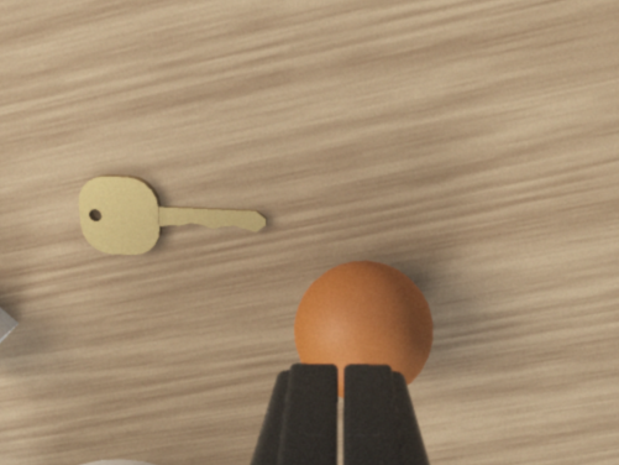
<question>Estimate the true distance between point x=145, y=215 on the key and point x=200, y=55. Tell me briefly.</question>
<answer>About 51 millimeters.</answer>
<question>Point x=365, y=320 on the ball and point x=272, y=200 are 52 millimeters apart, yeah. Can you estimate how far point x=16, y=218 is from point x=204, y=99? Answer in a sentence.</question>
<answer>I get 73 millimeters.</answer>
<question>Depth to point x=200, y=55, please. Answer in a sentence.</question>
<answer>The depth is 199 millimeters.</answer>
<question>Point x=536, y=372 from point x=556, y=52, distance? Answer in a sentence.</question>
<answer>I get 100 millimeters.</answer>
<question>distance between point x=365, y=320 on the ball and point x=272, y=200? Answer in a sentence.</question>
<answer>It's 52 millimeters, as stated.</answer>
